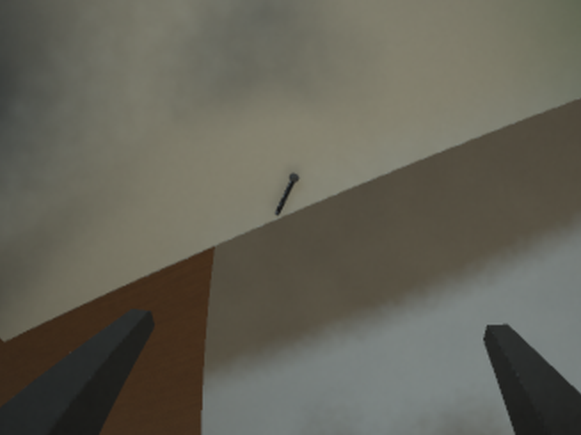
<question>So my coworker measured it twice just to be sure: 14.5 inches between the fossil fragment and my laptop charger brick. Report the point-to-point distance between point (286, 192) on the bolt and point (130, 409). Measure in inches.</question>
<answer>About 70.3 inches, straight-line.</answer>
